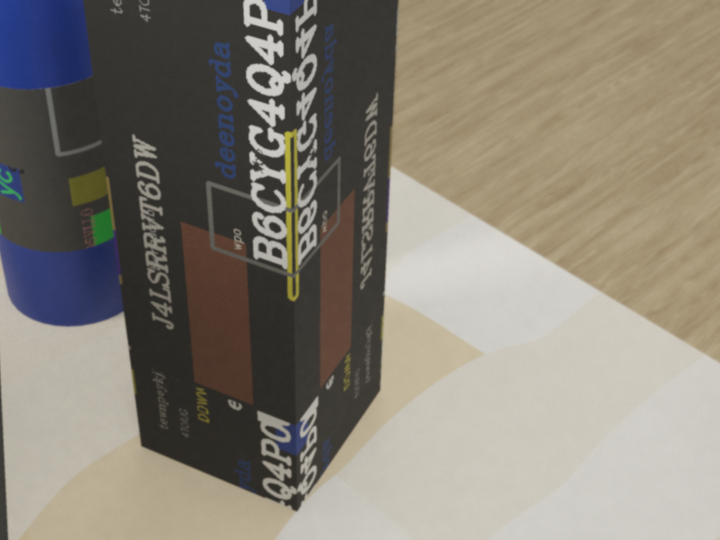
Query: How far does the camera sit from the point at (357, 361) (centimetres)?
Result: Close to 47.3 cm.
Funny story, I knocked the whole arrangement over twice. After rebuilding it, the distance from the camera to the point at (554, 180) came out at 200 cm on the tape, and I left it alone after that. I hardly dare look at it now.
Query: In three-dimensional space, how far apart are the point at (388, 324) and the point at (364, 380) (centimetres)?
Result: 5.7 cm
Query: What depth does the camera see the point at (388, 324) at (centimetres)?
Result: It's 53.8 cm away.
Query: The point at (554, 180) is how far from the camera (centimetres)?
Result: From what you told me, 200 cm.
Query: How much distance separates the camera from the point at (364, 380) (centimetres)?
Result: 48.6 cm from the camera.
